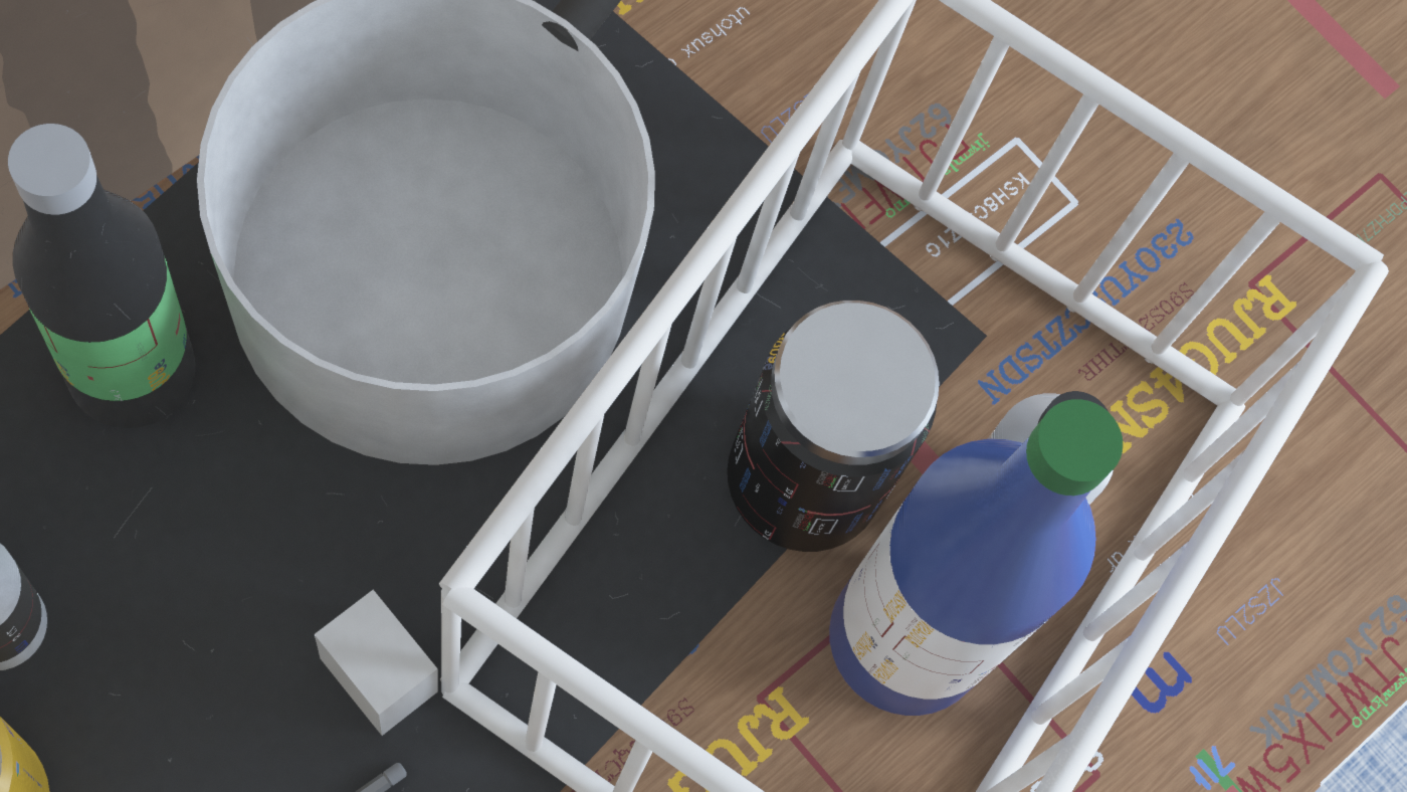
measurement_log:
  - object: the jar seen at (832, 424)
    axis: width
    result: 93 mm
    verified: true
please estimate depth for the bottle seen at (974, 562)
1072 mm

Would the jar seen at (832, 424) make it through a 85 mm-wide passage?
nope

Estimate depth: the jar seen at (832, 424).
1175 mm

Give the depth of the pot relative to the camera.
1386 mm

